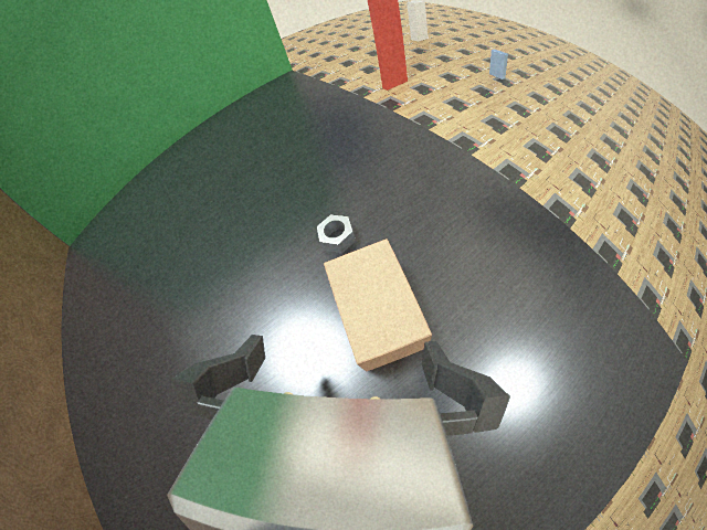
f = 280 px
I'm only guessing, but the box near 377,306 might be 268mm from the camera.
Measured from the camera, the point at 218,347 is 248mm away.
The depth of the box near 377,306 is 193mm.
